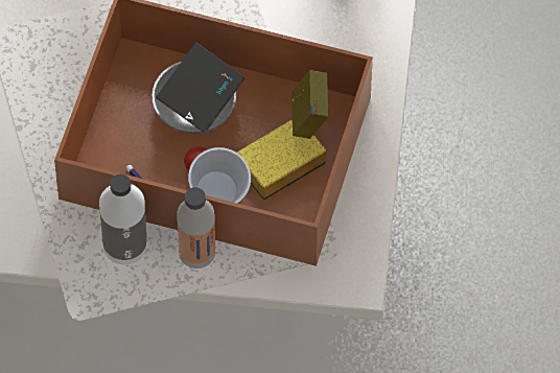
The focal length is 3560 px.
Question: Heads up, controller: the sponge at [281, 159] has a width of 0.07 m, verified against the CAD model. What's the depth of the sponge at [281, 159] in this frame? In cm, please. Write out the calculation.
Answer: Real span = 7.0 cm (as stated)
Opposite edges: (268, 134), (296, 180)
Span in the image = sqrt((296 - 268)**2 + (180 - 134)**2) = 54 px
Depth = focal length * real span / span in the image = 3560 * 7.0 / 54 = 461.5 cm
